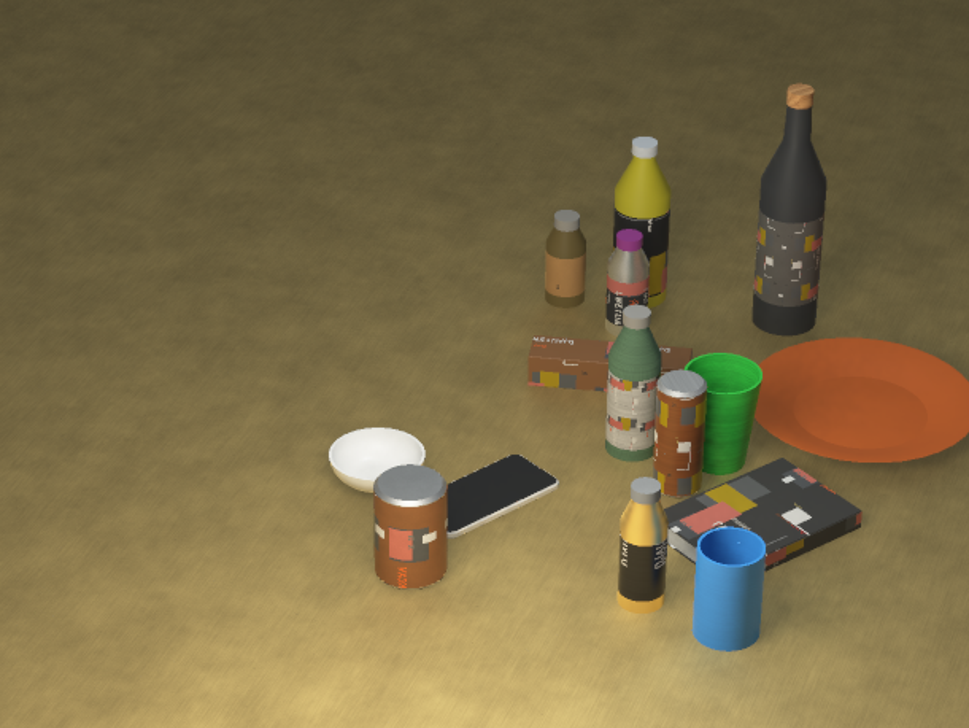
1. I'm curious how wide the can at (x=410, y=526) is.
7 cm or so.
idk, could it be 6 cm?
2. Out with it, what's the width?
Probably around 7 cm.
